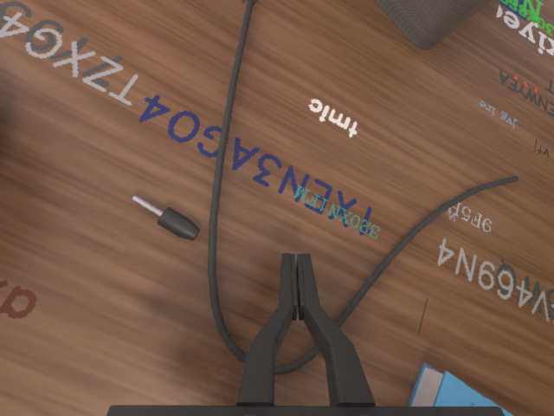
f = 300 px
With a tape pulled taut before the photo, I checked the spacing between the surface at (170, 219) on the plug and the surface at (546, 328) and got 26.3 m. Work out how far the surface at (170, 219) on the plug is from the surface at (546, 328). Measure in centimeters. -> Roughly 26.3 cm. The 26.3 m figure must have the wrong number or unit.
